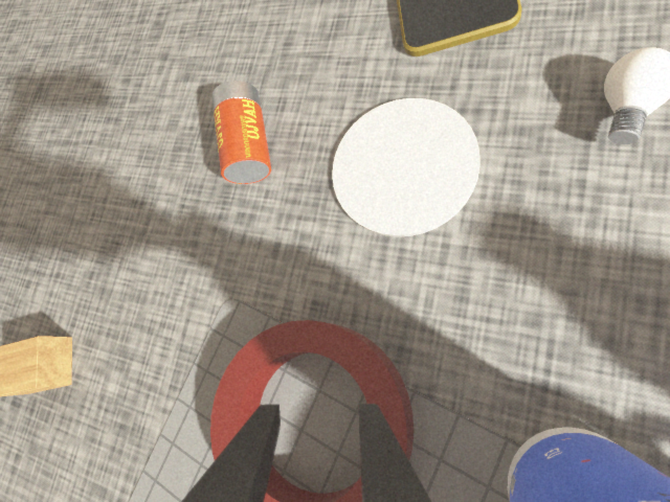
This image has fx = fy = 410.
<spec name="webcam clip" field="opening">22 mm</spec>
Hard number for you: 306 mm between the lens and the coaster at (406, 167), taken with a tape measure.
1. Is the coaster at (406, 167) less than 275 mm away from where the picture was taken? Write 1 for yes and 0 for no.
0
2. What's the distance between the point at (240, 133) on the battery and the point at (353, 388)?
210 mm
